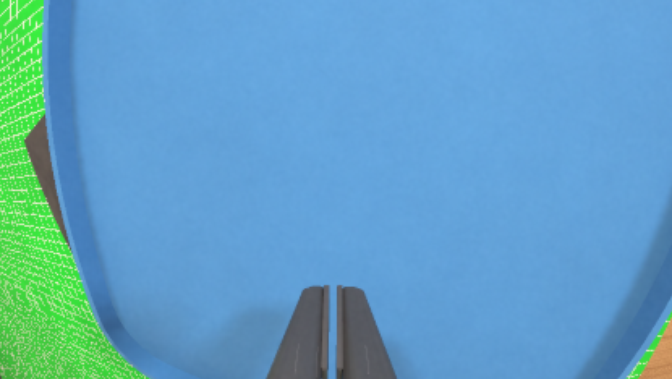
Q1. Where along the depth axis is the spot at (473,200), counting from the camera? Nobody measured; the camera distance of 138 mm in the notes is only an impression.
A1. about 110 mm

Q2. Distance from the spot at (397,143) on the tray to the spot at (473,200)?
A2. about 32 mm

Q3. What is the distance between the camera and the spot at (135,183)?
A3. about 143 mm

